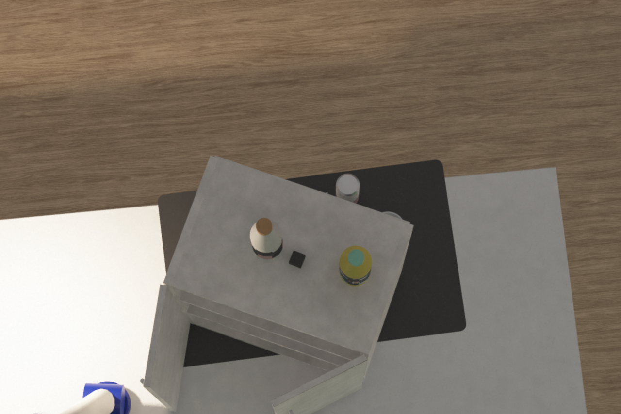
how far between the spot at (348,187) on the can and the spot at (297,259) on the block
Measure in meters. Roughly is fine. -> 0.5
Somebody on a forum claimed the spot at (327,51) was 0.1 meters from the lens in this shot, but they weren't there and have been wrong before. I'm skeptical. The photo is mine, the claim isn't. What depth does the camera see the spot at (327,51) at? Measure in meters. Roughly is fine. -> 4.7
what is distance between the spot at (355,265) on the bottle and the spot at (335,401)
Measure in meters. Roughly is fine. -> 0.8
